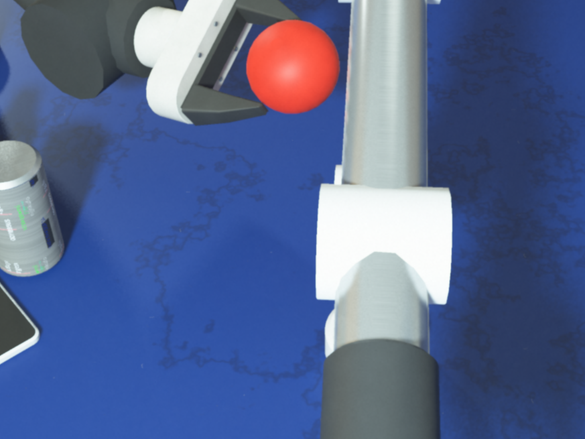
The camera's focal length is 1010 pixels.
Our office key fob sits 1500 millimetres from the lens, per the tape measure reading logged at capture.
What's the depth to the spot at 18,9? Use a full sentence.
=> The spot at 18,9 is at a depth of 1303 millimetres.
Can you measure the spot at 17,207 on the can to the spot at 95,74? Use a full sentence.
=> In the real scene, the spot at 17,207 on the can and the spot at 95,74 are separated by 160 millimetres, point to point.
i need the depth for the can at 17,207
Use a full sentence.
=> Relative to the camera, the can at 17,207 sits at a depth of 903 millimetres.
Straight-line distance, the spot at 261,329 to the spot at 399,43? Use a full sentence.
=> Between the spot at 261,329 and the spot at 399,43, the distance is 392 millimetres.
